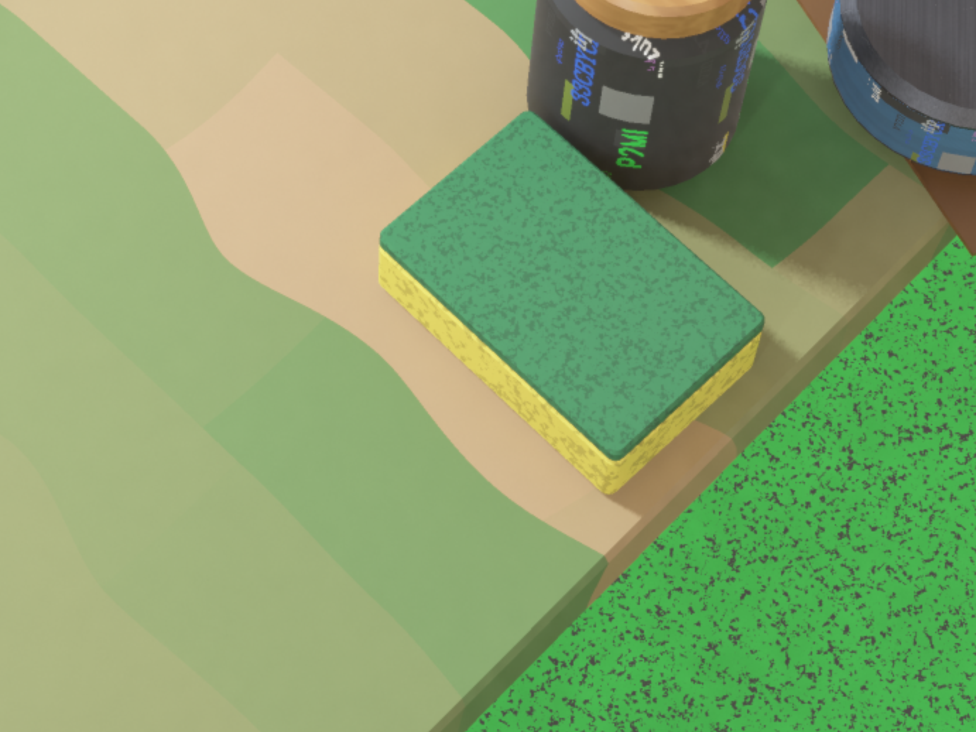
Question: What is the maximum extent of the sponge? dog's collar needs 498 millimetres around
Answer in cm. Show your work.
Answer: Depth ≈ 81.7 cm
Endpoints: (443, 179), (696, 416)
Size in the image = √((696 − 443)² + (416 − 179)²) = 347 px
Focal length ≈ 2860 px
Physical size = depth × size in the image / focal length = 81.7 × 347 / 2860 = 9.9 cm
